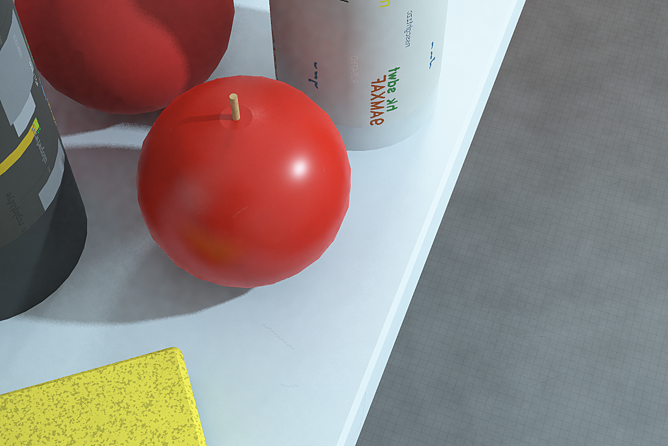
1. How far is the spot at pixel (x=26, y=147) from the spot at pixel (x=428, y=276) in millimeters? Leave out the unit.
1054
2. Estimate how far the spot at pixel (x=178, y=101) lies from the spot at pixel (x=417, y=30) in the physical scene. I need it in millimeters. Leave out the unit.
89
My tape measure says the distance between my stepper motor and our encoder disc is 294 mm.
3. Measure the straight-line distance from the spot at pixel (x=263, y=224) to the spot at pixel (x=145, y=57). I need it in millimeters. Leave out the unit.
88
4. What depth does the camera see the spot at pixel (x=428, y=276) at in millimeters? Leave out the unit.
1359
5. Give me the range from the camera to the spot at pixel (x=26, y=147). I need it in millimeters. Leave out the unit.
331
